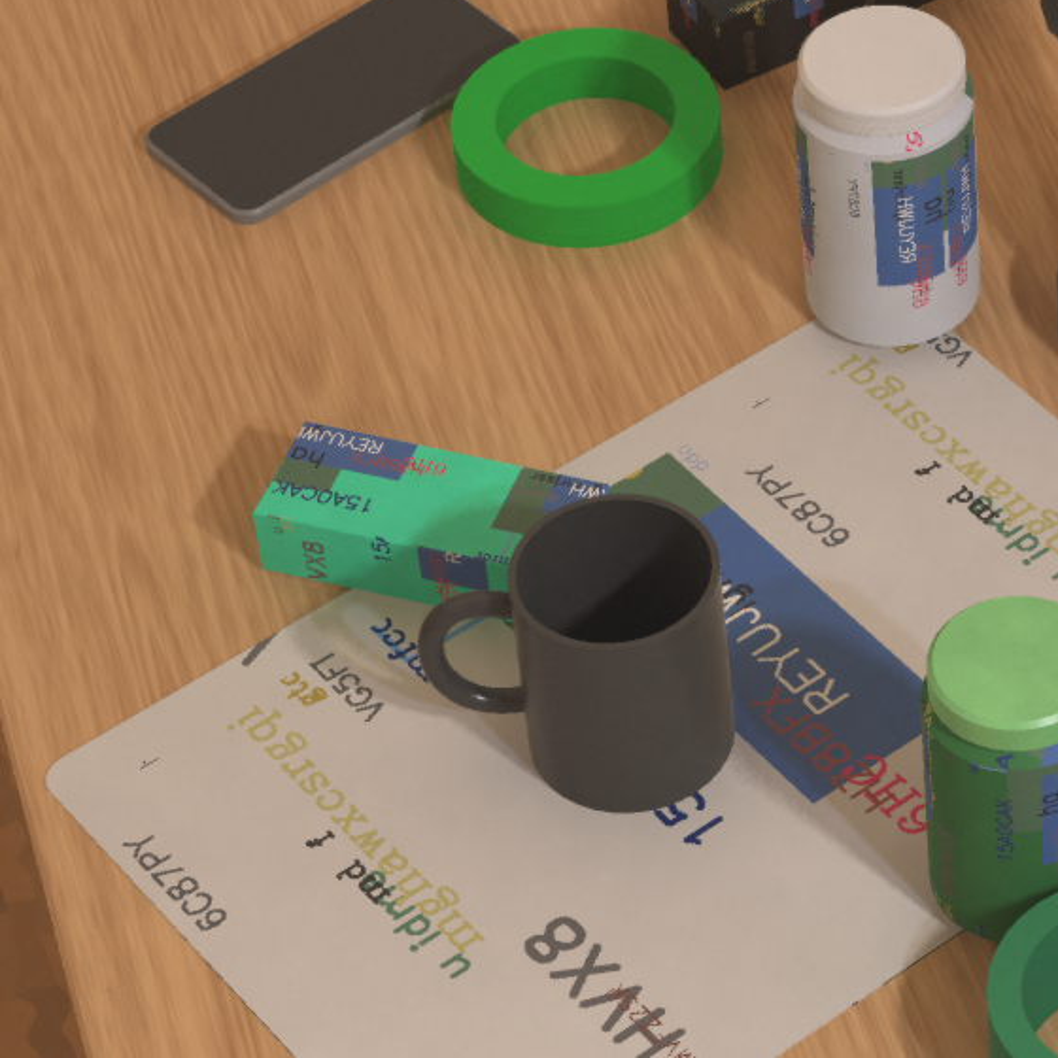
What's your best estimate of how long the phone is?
15 centimeters

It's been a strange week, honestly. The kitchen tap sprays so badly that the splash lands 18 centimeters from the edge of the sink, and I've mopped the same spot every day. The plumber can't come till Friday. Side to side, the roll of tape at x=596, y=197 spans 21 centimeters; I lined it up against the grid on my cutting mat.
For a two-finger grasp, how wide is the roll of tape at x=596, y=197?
21 centimeters

